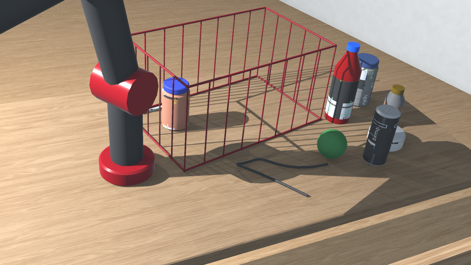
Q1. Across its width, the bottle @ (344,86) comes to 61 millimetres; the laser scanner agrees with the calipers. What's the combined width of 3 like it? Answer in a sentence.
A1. Going by the figure you gave, it's 183 millimetres.

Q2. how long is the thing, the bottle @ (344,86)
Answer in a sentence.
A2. The span of the bottle @ (344,86) along its longest direction is 203 millimetres.

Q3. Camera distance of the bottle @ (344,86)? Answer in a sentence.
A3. The bottle @ (344,86) has a depth from the camera of 1211 millimetres.

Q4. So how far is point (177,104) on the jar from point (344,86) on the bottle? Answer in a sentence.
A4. The distance from point (177,104) on the jar to point (344,86) on the bottle is 387 millimetres.

